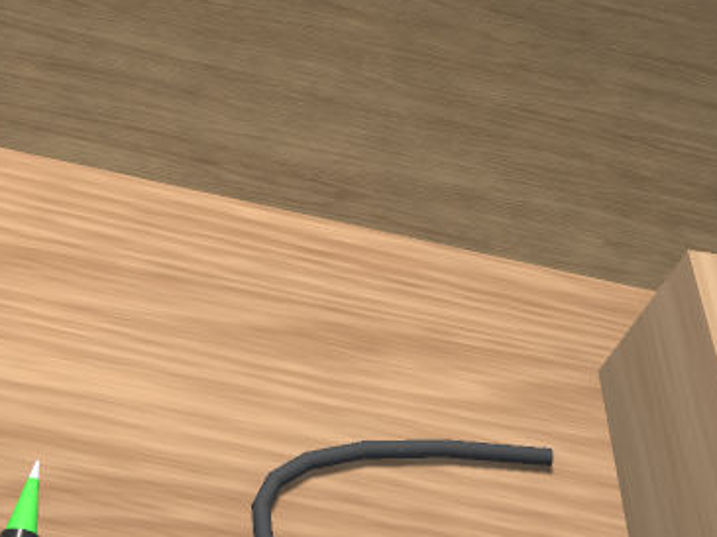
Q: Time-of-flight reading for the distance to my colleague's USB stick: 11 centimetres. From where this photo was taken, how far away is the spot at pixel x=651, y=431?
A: The spot at pixel x=651, y=431 has a depth from the camera of 30.3 centimetres.
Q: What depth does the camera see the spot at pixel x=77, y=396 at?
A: Relative to the camera, the spot at pixel x=77, y=396 sits at a depth of 29.6 centimetres.
